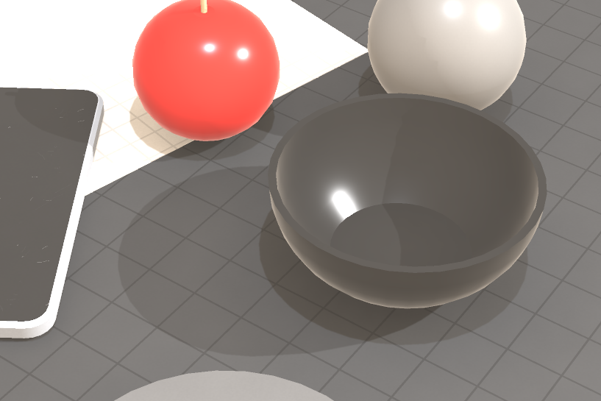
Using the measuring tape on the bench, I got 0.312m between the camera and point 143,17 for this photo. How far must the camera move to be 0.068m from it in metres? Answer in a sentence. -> Going by the figure you gave, it's 0.244m.
